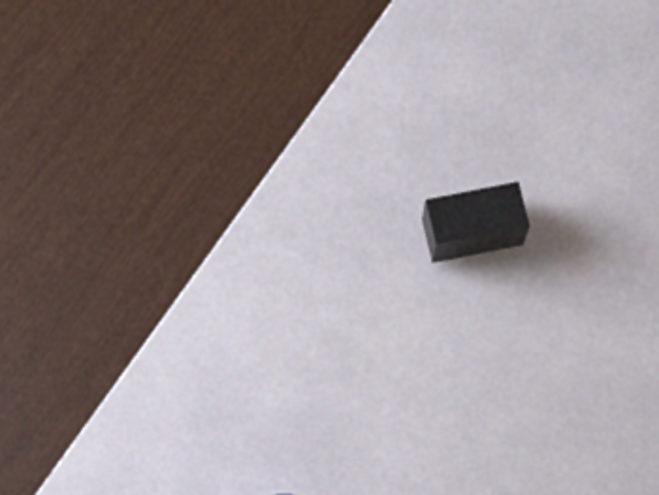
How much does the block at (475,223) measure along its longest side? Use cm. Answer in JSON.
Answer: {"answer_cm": 6.8}
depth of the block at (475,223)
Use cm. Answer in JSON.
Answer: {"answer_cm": 105.2}
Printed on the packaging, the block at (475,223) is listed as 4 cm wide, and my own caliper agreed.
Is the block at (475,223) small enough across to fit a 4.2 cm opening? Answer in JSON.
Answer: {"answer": true}
